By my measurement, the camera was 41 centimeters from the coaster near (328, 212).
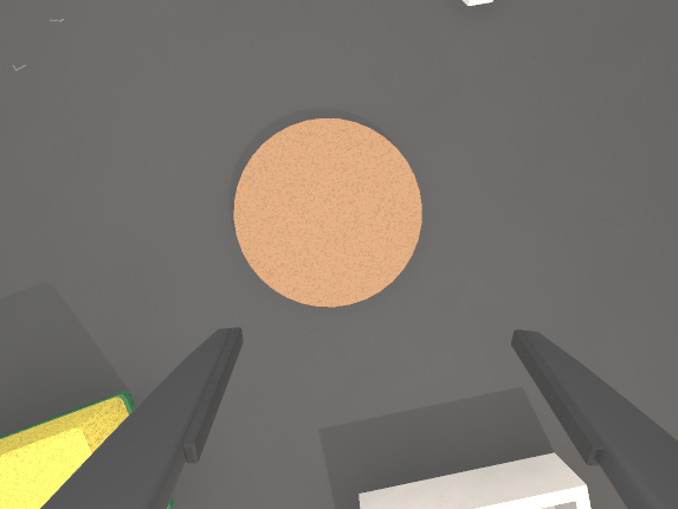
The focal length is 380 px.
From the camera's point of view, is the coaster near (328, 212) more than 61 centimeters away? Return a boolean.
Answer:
false
